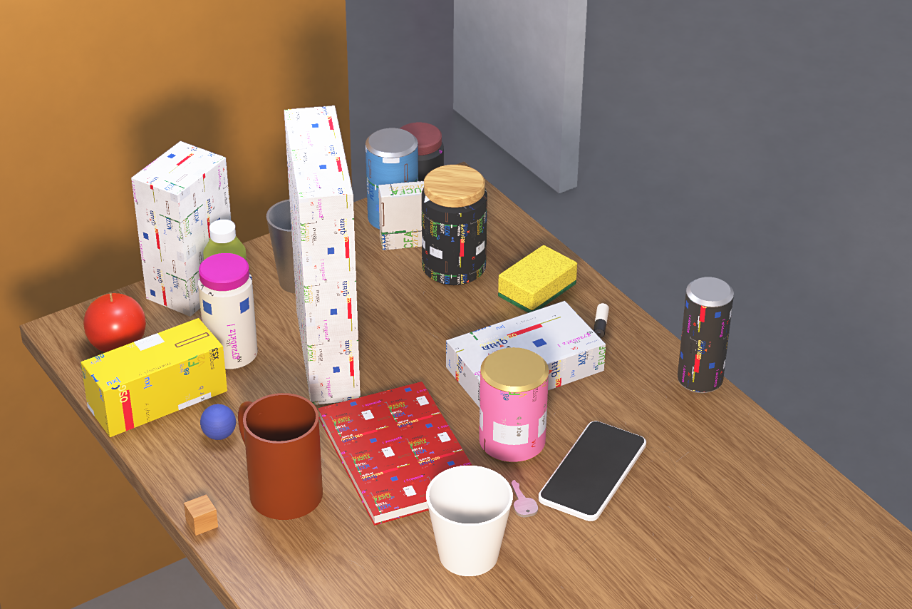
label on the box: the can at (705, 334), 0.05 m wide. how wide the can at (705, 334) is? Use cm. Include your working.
Actual size = 5.0 cm (your figure)
Answer: 5.0 cm
